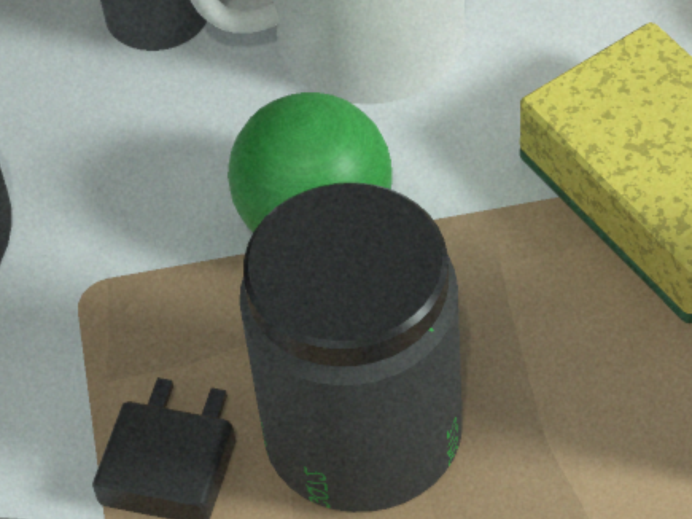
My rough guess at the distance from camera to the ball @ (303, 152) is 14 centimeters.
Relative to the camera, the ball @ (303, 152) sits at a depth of 84.3 centimeters.
